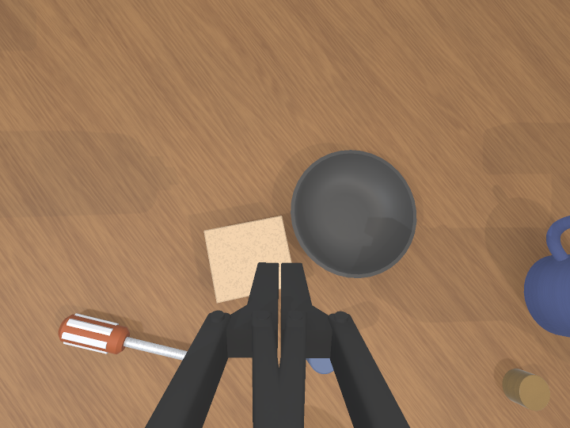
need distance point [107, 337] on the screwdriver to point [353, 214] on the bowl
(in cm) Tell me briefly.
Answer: Somewhere around 21.8 cm.
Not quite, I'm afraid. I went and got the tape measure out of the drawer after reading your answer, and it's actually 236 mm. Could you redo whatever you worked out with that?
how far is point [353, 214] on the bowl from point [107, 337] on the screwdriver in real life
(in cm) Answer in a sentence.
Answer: No need to estimate: it's 23.6 cm.
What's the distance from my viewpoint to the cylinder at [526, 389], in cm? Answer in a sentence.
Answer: The camera is 31.6 cm from the cylinder at [526, 389].
